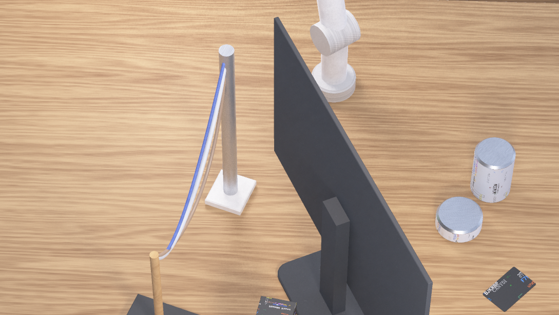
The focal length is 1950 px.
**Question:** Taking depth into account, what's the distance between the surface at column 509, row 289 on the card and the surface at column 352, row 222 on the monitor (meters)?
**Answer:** 0.41 meters

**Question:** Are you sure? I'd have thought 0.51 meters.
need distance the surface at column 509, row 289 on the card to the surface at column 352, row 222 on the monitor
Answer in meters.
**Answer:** 0.41 meters

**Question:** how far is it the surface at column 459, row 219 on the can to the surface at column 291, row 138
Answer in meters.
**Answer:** 0.36 meters

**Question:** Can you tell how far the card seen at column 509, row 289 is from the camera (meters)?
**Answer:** 3.47 meters

